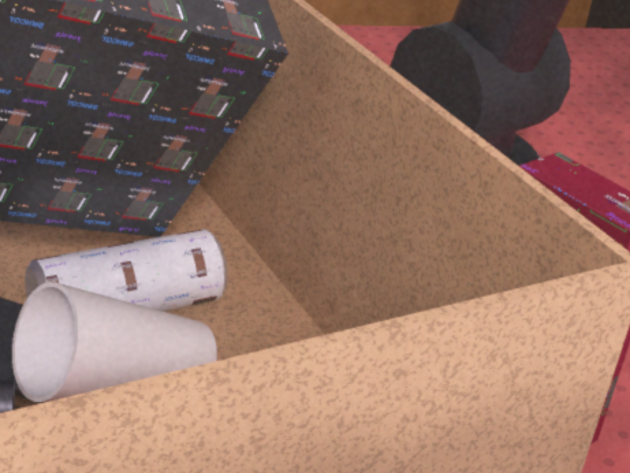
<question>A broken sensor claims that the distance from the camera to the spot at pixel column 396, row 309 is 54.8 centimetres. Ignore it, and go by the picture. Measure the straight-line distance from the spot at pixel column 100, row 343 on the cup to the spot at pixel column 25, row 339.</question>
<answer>6.6 centimetres</answer>
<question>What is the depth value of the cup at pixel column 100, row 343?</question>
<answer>63.6 centimetres</answer>
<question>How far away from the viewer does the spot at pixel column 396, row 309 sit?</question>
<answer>70.4 centimetres</answer>
